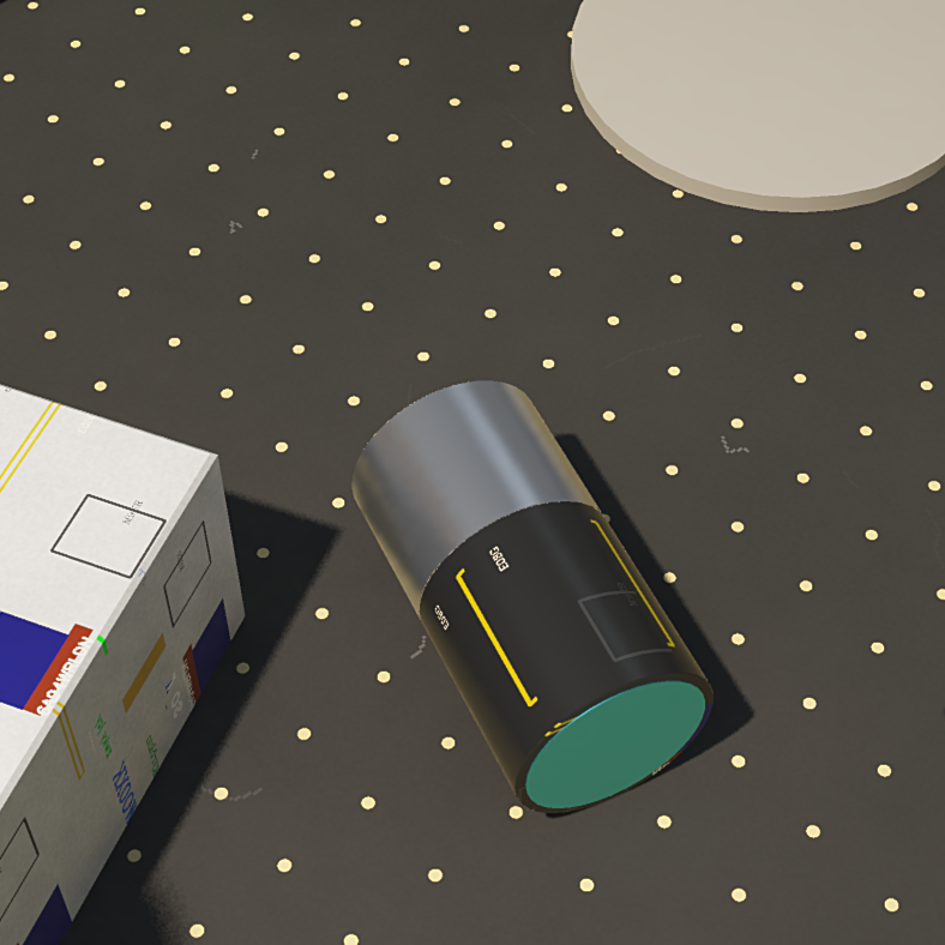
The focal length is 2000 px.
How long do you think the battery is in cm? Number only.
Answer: 6.8
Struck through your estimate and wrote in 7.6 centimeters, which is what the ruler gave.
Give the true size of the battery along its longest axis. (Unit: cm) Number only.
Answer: 7.6
